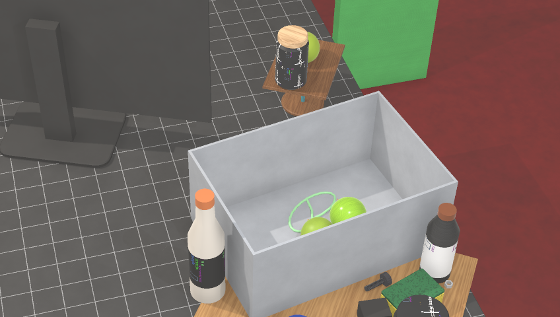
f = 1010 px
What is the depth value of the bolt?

The depth is 5.7 feet.

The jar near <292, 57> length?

0.4 feet, roughly.

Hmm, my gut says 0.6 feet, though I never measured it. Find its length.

That's around 0.4 feet.

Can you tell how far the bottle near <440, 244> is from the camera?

Maybe 5.5 feet.

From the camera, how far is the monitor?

Around 6.1 feet.

